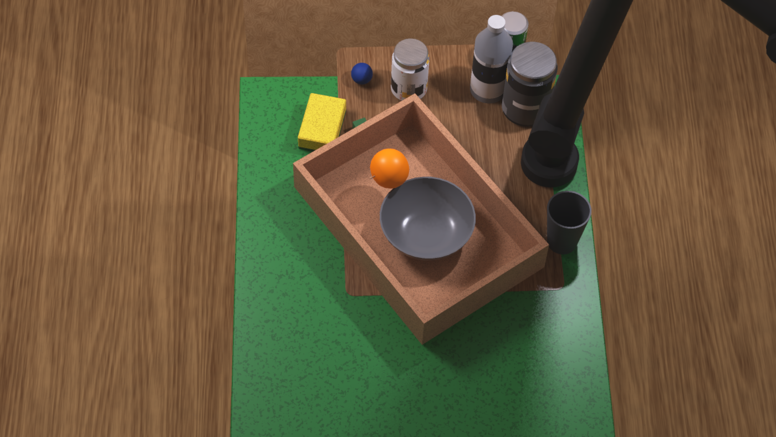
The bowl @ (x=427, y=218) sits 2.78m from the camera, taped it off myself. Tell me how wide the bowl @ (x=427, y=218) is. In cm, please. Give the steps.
Distance = 278.0 cm (given)
Edges: (396, 248), (458, 187)
Size in pixels = √((458 − 396)² + (248 − 187)²) = 87 px
Focal length ≈ 1620 px
Real size = distance × size in pixels / focal length = 278.0 × 87 / 1620 = 14.9 cm
